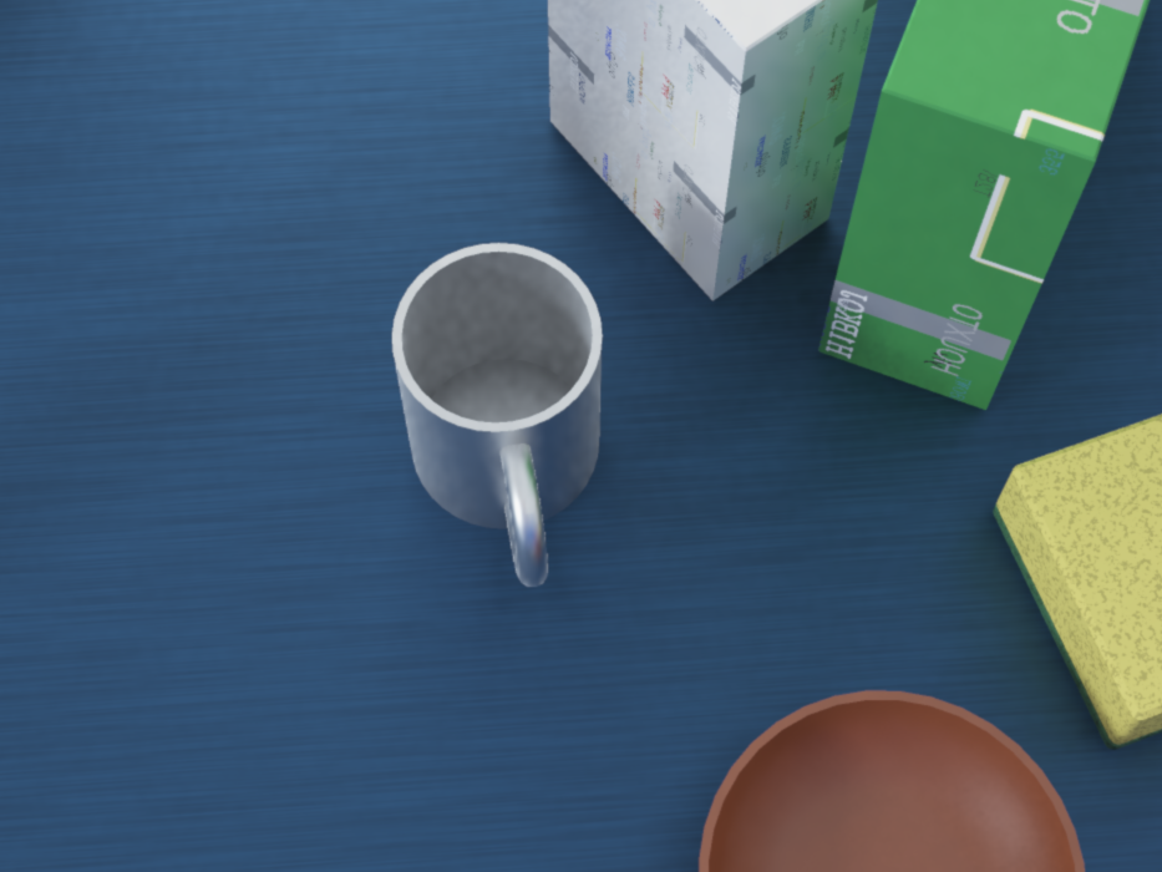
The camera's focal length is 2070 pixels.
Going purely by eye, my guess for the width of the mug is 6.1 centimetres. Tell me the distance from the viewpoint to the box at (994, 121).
I'd estimate 59.4 centimetres.
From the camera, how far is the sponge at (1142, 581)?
67.9 centimetres or so.
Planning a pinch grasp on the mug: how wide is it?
It measures about 6.4 centimetres.
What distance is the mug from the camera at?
Close to 74.8 centimetres.
